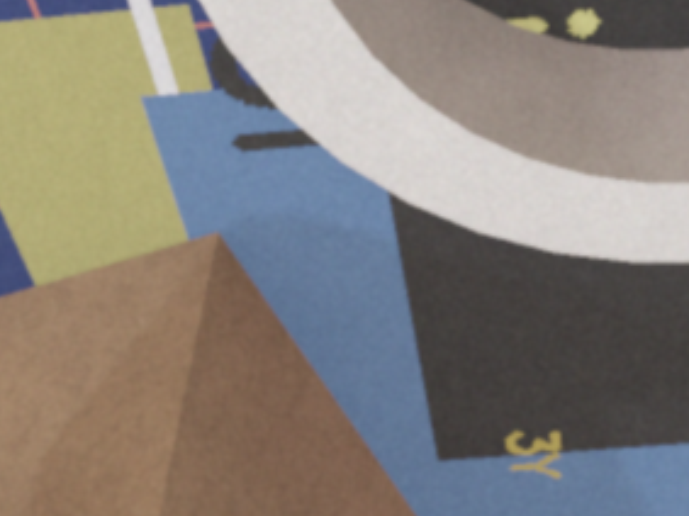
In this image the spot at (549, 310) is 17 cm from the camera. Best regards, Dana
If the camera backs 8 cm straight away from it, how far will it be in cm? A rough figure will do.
25 cm
